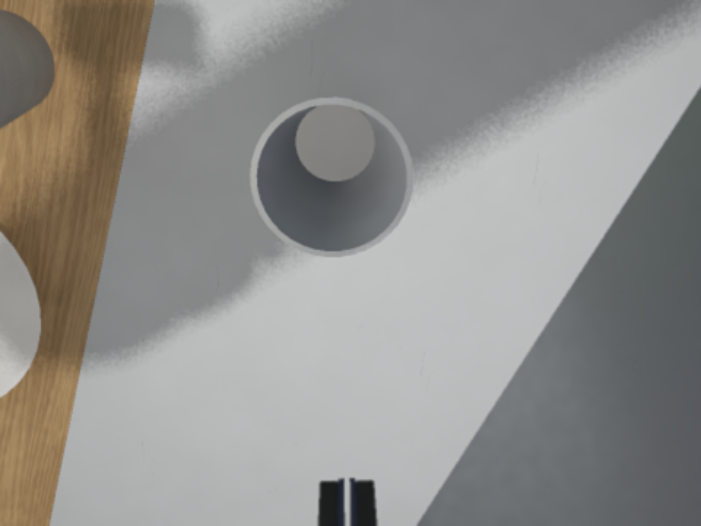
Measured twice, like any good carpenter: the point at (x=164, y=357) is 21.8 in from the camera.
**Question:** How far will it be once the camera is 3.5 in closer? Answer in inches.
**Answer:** 18.3 in

